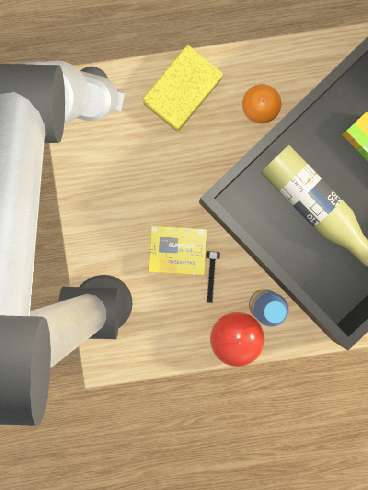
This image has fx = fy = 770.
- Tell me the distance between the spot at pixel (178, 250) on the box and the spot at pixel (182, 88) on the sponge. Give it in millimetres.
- The 3D distance between the spot at pixel (178, 250) on the box and the spot at pixel (182, 88) on the sponge comes to 247 mm.
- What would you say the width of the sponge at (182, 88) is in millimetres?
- Measured across, the sponge at (182, 88) comes to 74 mm.
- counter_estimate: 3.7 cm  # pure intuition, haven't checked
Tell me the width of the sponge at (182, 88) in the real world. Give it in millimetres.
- Edge to edge, the sponge at (182, 88) spans 74 mm.
